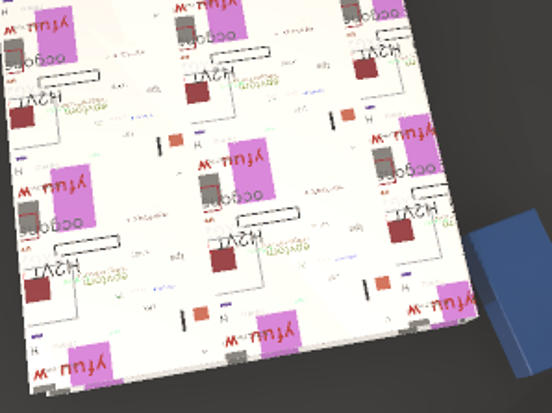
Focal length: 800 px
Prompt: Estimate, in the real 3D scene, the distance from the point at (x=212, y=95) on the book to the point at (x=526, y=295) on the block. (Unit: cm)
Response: 11.7

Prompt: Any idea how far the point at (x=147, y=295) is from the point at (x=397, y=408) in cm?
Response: 8.6

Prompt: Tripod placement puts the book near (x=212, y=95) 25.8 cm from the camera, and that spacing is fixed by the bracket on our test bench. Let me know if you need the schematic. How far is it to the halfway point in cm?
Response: 12.9

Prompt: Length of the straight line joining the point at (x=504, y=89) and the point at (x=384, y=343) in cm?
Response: 10

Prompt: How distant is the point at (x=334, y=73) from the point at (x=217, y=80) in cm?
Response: 3.8

